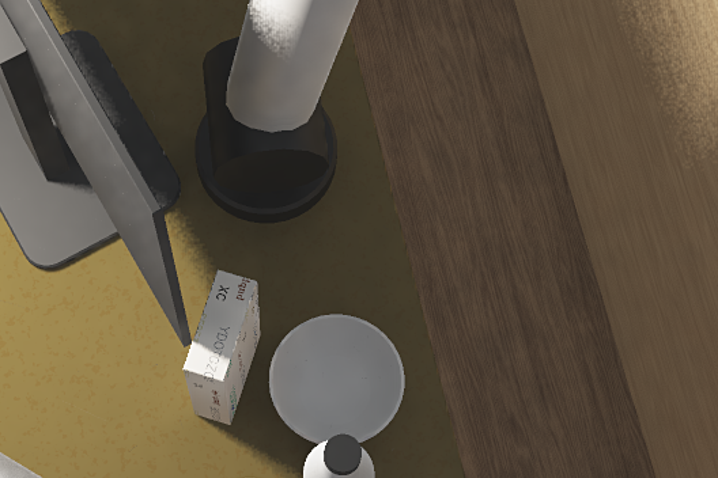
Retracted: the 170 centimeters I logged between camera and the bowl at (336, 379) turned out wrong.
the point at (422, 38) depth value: 228 centimeters.
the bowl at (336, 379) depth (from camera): 146 centimeters.
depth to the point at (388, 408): 143 centimeters.
